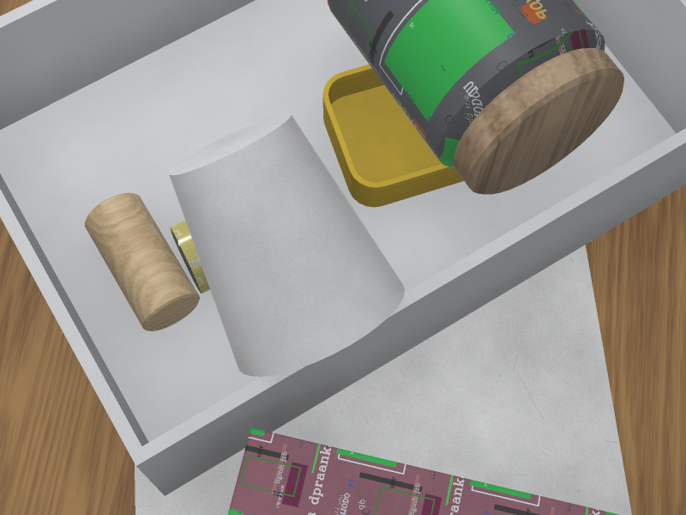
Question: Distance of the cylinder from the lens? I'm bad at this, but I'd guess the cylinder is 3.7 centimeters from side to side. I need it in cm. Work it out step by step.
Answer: Physical span ≈ 2.7 cm
Opposite edges: (114, 277), (168, 244)
Span in the image = √((168 − 114)² + (277 − 244)²) = 63 px
Focal length ≈ 1090 px
Distance from the camera = focal length × physical span / span in the image = 1090 × 2.7 / 63 = 46.7 cm
